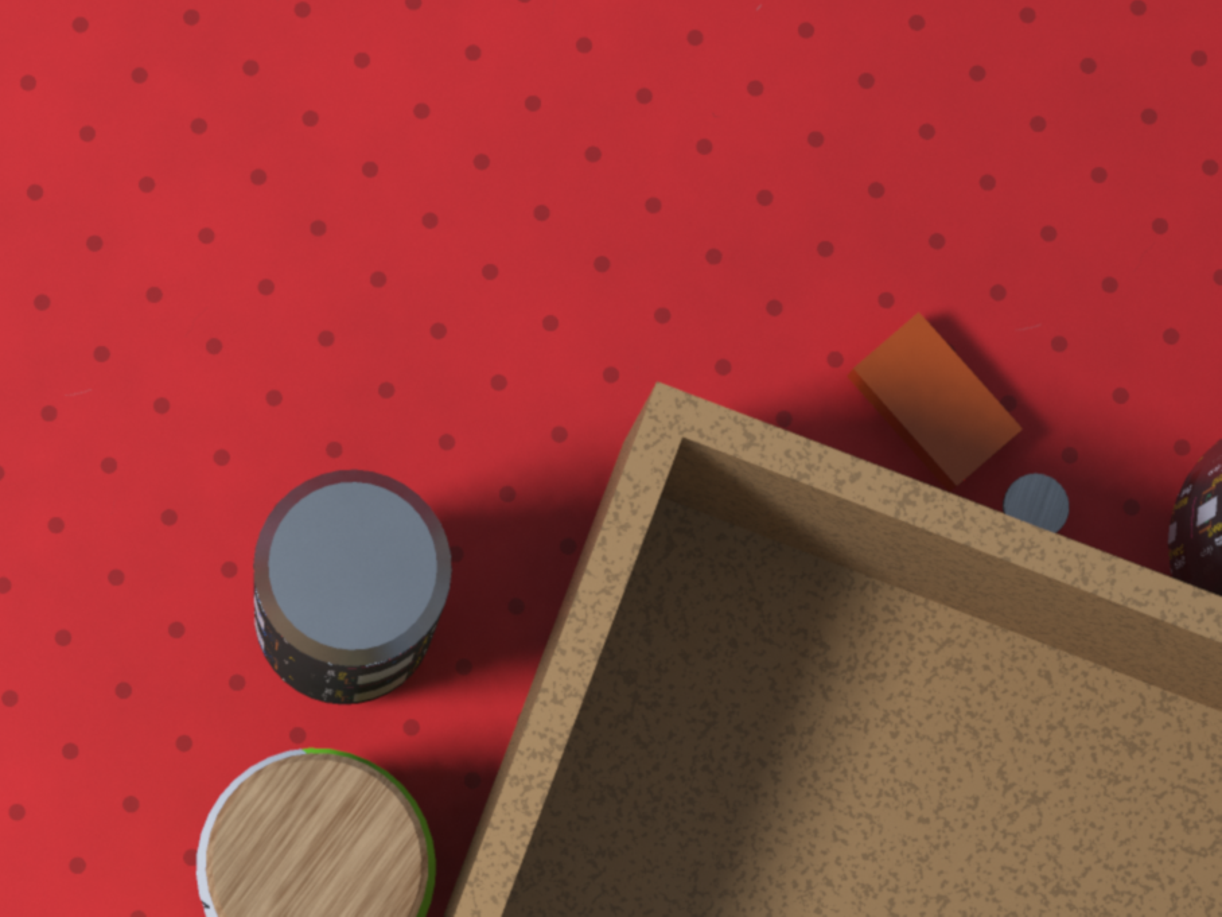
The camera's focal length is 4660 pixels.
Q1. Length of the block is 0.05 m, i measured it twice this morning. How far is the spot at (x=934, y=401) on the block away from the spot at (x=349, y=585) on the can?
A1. 0.24 m.

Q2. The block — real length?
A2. 0.05 m.

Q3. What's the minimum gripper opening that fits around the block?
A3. 0.03 m.

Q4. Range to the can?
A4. 1.37 m.

